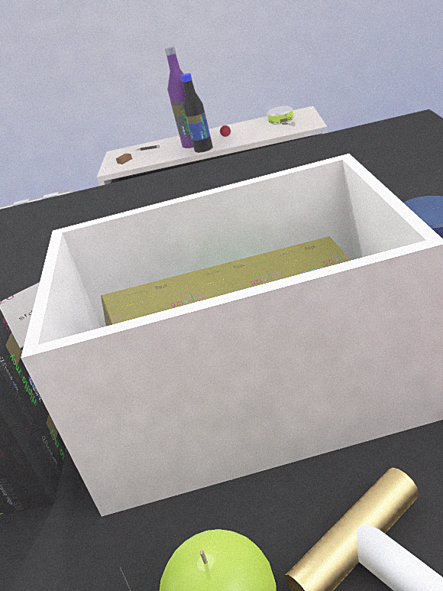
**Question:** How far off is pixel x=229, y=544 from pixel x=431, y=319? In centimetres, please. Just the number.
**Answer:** 21.3

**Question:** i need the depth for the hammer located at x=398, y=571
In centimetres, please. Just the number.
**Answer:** 36.7

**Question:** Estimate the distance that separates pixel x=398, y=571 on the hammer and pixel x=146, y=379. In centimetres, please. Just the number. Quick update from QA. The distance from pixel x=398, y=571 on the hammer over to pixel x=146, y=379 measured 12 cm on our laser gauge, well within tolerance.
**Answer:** 12

